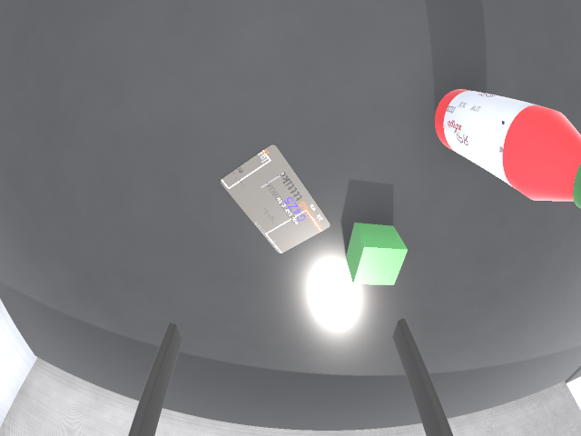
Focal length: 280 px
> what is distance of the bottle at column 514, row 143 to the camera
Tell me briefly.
Somewhere near 10.8 cm.
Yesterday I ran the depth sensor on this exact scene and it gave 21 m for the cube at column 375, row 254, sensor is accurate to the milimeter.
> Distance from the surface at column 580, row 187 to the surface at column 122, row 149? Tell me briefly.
Just about 30.4 cm.
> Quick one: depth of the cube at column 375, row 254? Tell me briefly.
Roughly 20.8 cm. The 21 m figure must have the wrong number or unit.
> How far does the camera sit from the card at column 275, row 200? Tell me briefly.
22.6 cm, roughly.
